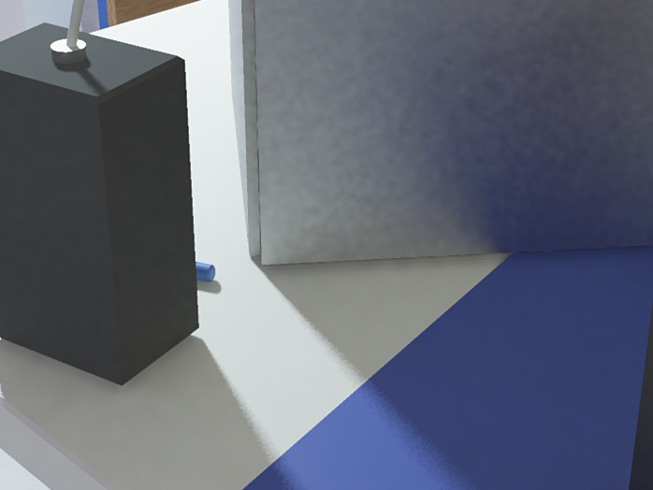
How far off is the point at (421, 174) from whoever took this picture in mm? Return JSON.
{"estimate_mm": 669}

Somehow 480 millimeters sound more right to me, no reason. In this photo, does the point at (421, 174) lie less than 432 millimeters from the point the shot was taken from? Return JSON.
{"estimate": false}

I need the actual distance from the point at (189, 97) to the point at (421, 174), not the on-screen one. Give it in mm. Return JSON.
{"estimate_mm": 243}

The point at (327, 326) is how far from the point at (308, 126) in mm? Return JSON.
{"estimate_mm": 91}

